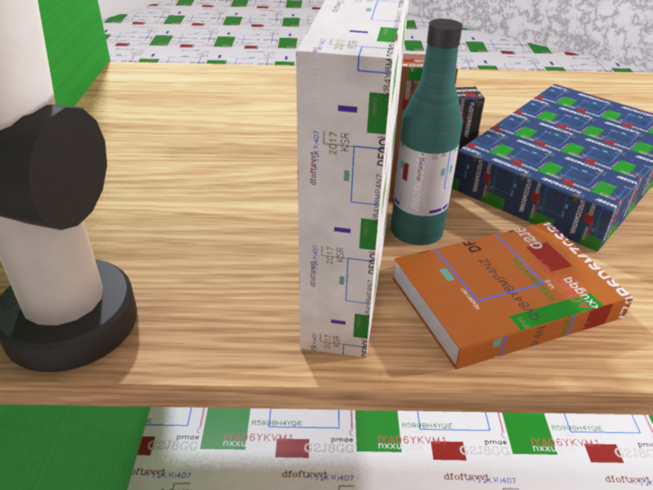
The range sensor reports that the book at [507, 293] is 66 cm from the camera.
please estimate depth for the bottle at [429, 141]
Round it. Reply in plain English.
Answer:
Relative to the camera, the bottle at [429, 141] sits at a depth of 68 cm.
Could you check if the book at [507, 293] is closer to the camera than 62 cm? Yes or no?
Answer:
no
